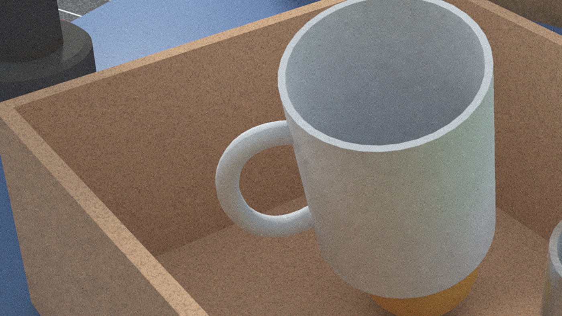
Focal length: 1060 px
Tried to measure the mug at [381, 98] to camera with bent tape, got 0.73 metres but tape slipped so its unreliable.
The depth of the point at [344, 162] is 0.403 metres.
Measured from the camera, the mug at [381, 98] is 0.491 metres away.
